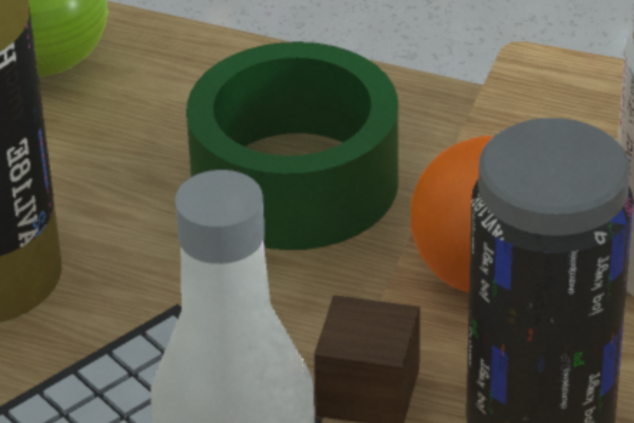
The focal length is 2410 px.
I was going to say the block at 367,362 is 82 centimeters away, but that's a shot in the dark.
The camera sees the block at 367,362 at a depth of 103.8 centimeters.
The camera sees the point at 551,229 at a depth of 94.7 centimeters.
